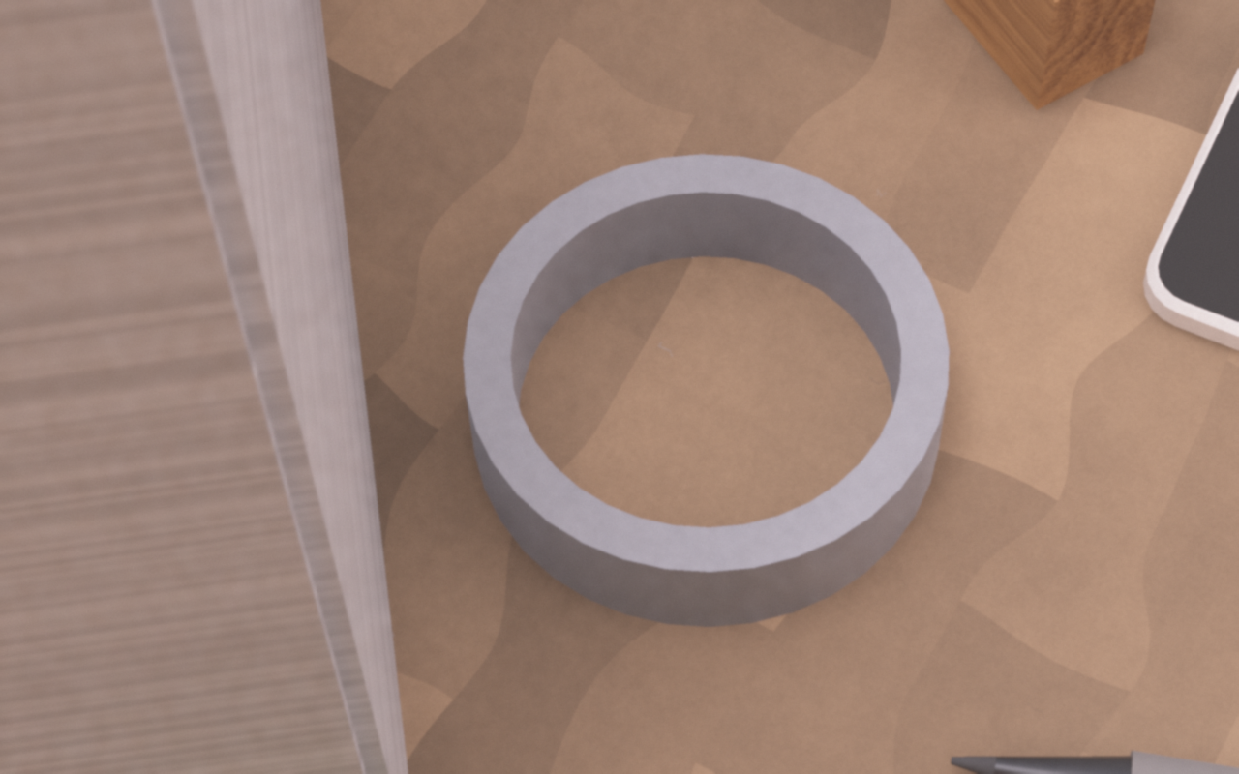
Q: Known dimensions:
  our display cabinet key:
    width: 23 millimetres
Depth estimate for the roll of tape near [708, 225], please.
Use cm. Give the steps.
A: Actual span ≈ 9.3 cm
Edge pixels: (466, 390), (947, 390)
Apparent span = 947 - 466 = 481 px
Focal length ≈ 2820 px
Depth = focal length × actual span / apparent span = 2820 × 9.3 / 481 = 54.5 cm
